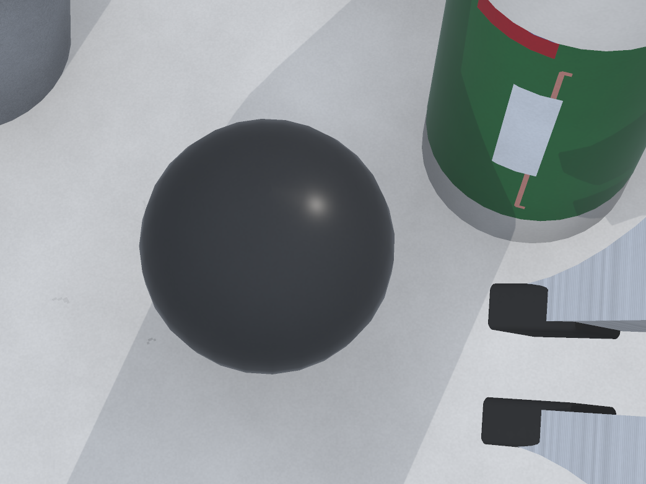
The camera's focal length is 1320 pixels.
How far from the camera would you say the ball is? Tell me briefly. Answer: Depth: 314 mm.
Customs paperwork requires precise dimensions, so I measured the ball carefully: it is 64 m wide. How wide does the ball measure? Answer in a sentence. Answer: It looks closer to 64 mm, so I'd double-check that 64 m.
